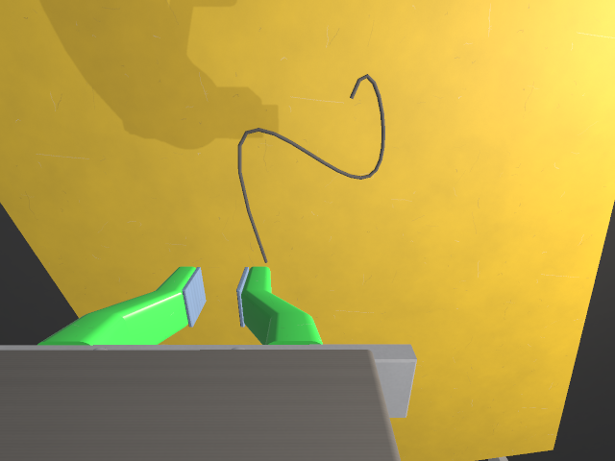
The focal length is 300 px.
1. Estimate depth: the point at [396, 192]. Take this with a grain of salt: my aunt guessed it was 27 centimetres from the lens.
about 37.6 centimetres
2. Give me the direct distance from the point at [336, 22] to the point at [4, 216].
about 172.2 centimetres
